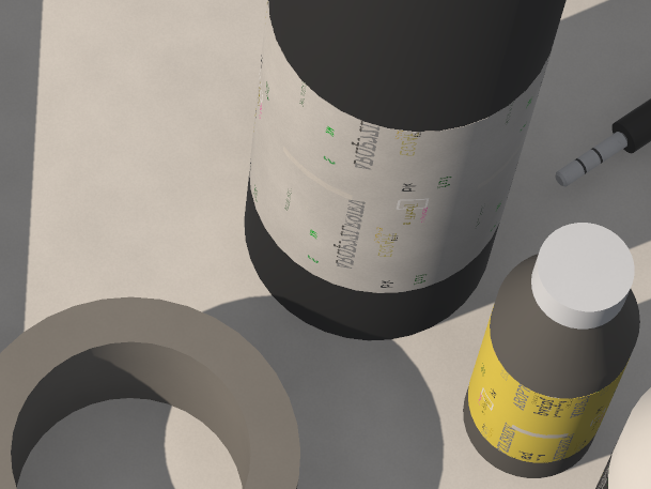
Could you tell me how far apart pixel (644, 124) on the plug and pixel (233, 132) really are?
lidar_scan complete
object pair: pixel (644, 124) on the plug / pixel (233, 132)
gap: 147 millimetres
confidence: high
147 millimetres
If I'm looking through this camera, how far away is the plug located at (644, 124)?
983 millimetres
